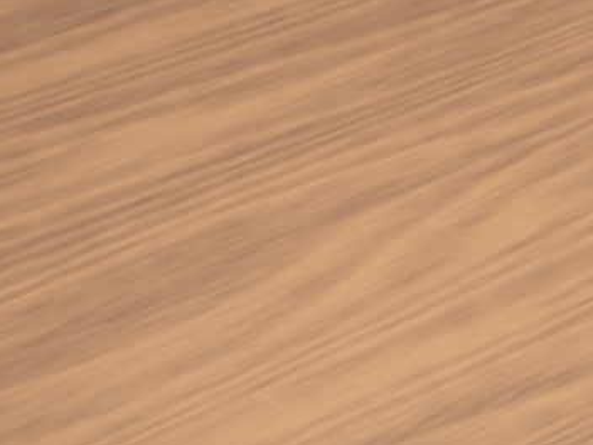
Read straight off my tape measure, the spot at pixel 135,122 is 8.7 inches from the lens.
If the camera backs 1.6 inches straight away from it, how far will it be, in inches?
Going by the figure you gave, it's 10.3 inches.

